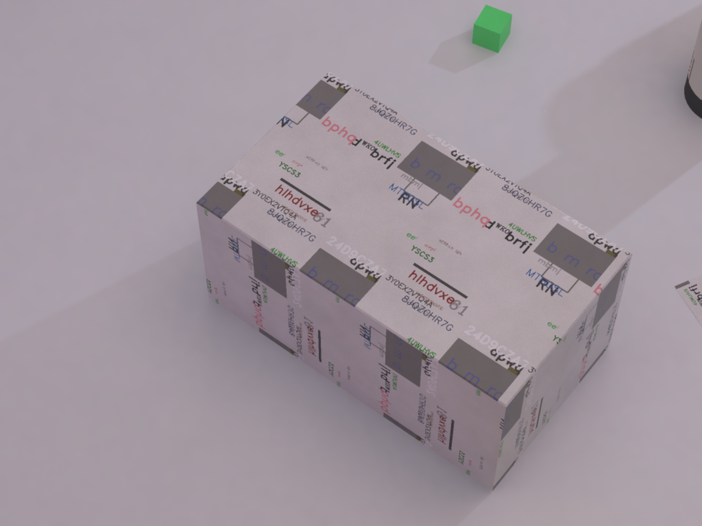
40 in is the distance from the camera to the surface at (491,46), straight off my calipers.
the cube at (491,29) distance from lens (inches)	39.6
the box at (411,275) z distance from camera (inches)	32.4
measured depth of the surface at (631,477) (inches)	34
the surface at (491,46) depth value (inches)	40
